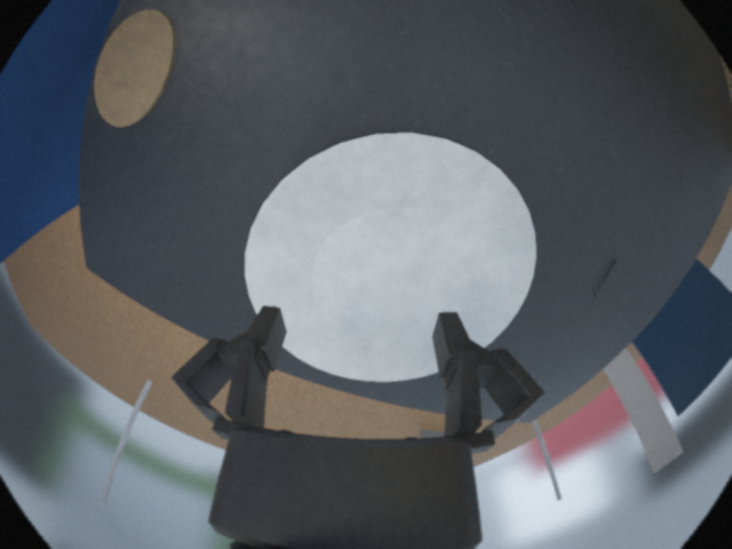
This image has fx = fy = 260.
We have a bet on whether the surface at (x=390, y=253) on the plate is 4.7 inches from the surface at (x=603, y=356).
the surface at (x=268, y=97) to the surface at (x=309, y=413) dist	90.4 inches.
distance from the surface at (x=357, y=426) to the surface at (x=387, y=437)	18.5 inches.
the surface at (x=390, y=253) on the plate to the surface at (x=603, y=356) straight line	19 inches.
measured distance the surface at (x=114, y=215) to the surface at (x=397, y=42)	11.3 inches.
